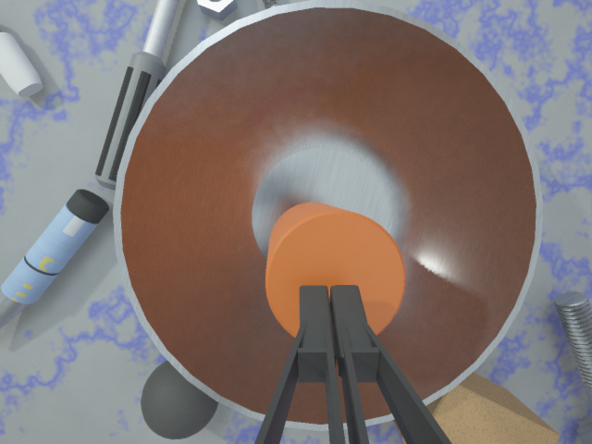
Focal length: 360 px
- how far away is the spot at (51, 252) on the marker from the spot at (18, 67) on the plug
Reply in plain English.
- roughly 9.4 centimetres
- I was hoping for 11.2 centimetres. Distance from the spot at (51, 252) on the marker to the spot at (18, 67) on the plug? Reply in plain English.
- About 9.4 centimetres.
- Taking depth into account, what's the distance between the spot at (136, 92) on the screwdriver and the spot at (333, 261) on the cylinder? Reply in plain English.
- Somewhere around 13.2 centimetres.
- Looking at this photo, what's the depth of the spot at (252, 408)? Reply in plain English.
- Around 15.9 centimetres.
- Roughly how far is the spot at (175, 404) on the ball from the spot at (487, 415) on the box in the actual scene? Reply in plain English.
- Estimated: 15.2 centimetres.
